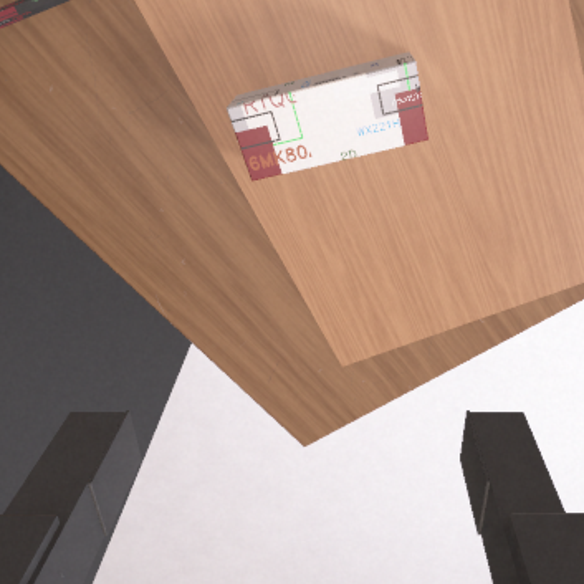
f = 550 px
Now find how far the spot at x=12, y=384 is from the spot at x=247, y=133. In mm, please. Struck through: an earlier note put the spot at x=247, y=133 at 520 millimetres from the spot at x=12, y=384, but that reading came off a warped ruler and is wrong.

501 millimetres

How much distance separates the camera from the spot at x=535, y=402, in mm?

1267 millimetres

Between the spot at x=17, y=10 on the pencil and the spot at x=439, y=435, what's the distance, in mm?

1253 millimetres

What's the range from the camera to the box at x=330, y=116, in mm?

327 millimetres

